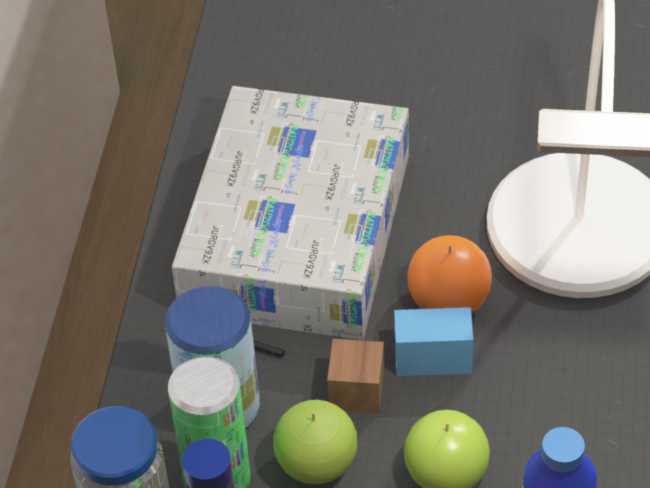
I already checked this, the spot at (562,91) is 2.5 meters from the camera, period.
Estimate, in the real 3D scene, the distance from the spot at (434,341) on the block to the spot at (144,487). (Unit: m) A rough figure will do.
0.4 meters

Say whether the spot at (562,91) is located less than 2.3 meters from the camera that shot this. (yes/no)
no

